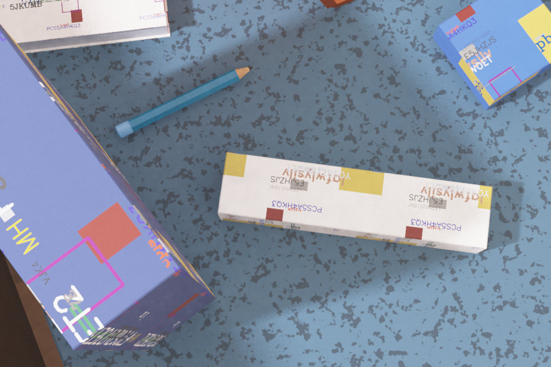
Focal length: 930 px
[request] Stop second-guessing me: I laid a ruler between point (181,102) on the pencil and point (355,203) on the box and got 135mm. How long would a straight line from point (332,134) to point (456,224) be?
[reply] Straight line: 103mm.
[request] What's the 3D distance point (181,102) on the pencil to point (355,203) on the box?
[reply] 135mm
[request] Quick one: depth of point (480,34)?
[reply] It's 604mm away.
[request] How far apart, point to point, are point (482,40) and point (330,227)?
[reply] I get 159mm.
